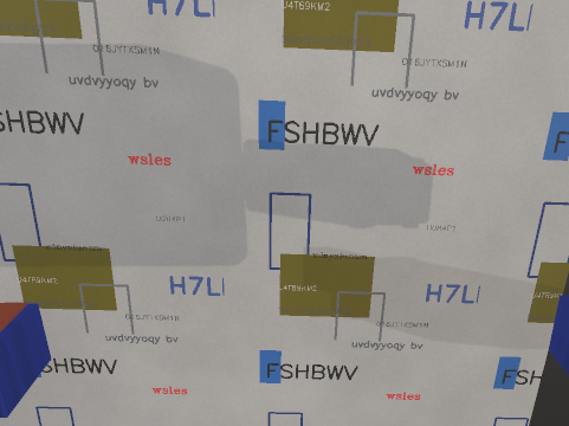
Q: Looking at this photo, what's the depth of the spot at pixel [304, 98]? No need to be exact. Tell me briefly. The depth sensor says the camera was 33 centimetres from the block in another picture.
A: 15 centimetres from the camera.
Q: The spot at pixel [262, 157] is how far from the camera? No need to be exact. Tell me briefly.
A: Roughly 16 centimetres.
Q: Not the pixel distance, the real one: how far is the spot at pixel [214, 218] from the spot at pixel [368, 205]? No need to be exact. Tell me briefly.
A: Looks like 5 centimetres.
